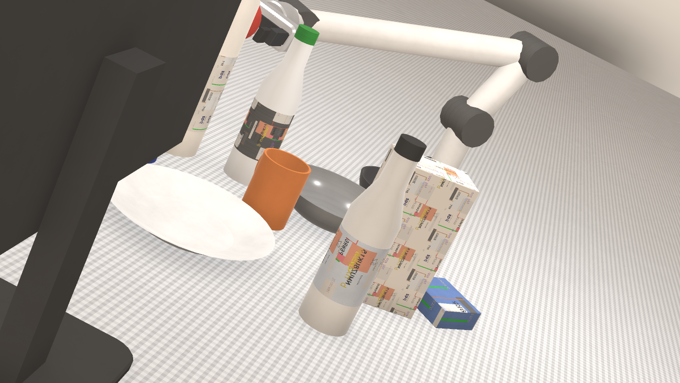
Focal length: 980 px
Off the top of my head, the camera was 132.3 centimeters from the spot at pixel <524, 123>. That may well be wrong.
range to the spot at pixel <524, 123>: 271.2 centimeters
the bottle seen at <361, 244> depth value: 103.4 centimeters
